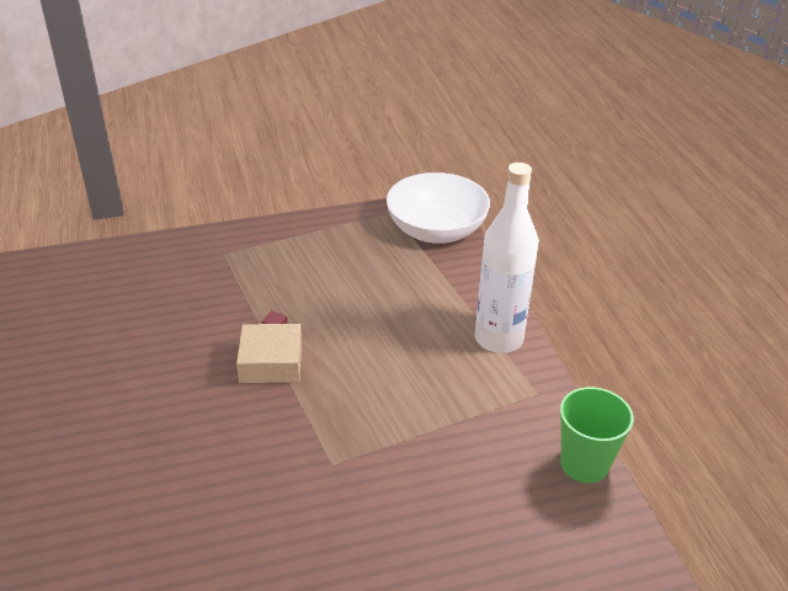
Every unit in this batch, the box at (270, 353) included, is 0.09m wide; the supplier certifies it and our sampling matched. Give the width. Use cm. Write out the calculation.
Physical size ≈ 9.0 cm (from the question)
So the width is 9.0 cm.
